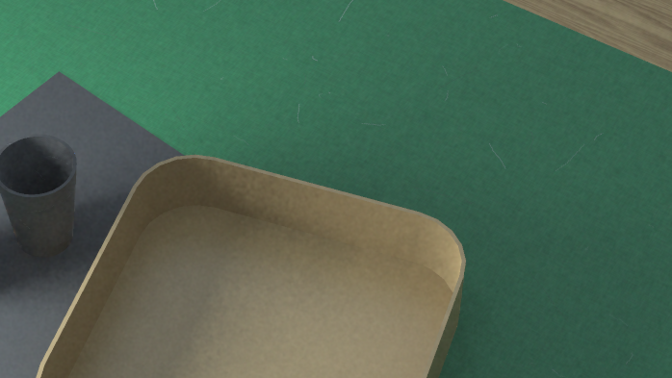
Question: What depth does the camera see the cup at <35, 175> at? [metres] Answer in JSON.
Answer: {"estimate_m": 1.78}

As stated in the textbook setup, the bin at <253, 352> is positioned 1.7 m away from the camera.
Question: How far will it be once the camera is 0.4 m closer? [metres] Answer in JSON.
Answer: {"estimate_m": 1.3}

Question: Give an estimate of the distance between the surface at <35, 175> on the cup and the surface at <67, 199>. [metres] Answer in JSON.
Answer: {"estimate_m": 0.06}

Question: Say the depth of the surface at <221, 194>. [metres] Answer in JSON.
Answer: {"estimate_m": 1.79}

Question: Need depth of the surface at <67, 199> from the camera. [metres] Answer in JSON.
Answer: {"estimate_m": 1.71}

